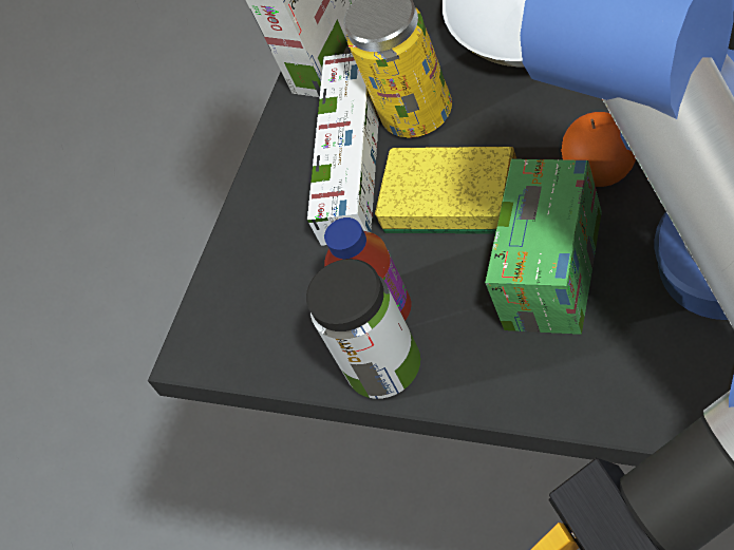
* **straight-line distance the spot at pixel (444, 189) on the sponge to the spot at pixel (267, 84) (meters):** 1.558
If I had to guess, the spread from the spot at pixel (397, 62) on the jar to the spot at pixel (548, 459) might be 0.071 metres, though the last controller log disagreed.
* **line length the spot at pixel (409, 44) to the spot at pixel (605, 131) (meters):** 0.18
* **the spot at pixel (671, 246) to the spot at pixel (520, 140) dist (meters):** 0.202
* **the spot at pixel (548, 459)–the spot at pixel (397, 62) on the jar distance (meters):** 1.065
